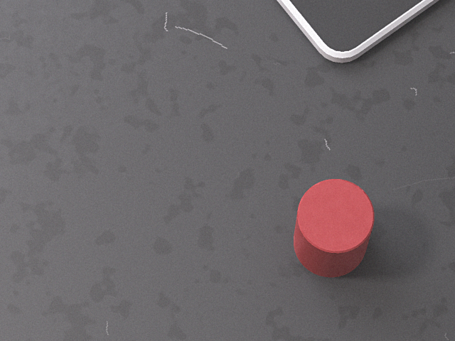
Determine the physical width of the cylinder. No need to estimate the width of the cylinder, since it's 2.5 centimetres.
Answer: 2.5 centimetres
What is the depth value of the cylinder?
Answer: 60.5 centimetres
